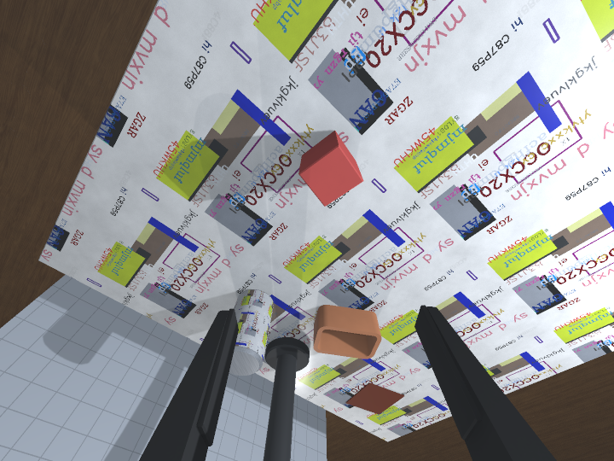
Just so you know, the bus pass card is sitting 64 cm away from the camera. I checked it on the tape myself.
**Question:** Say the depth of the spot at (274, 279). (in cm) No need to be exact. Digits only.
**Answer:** 47

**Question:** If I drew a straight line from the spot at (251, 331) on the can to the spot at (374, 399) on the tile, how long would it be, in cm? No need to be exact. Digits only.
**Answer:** 42

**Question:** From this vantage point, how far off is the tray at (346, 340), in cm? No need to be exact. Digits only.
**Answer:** 52

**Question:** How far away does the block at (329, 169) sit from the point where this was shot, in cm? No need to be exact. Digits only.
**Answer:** 29

